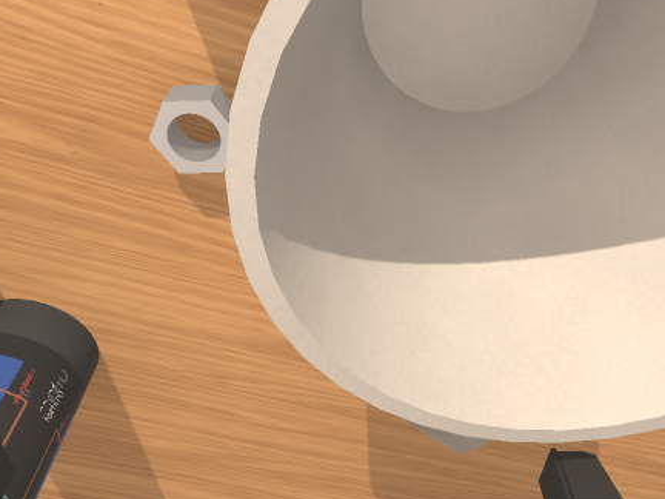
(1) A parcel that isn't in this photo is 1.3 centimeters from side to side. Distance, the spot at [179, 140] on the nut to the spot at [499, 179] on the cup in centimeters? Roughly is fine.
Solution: 8
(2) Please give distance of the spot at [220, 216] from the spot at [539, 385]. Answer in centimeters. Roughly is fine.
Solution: 11
